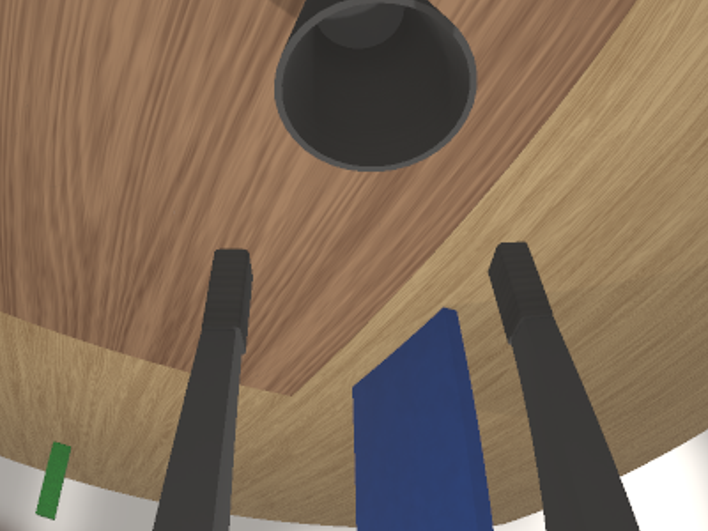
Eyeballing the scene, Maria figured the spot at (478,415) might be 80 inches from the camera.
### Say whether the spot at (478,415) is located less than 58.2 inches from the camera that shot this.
nope

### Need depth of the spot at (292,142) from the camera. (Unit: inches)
around 12.4 inches

